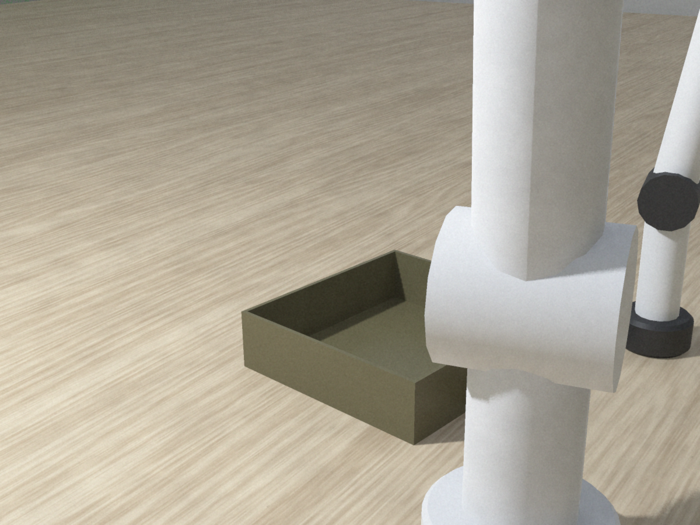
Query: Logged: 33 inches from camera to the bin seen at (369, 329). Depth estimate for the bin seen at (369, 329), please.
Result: 33 inches.
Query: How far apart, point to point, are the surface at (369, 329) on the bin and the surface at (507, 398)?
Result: 14.2 inches.
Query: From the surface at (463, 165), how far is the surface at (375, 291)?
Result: 21 inches.
